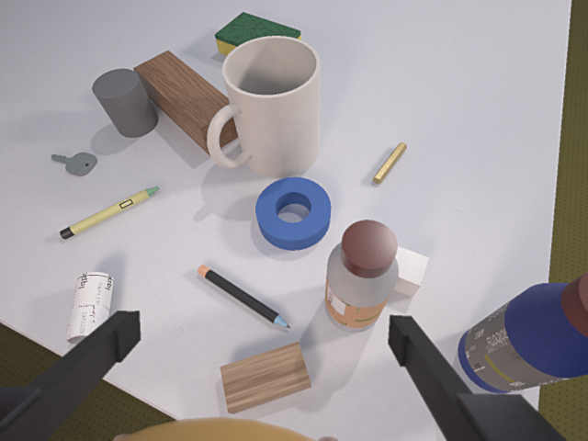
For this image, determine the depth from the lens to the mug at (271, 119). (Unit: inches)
11.3 inches
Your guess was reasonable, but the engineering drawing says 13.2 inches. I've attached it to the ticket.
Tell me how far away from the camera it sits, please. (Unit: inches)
13.2 inches
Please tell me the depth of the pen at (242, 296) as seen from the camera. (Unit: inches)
12.9 inches
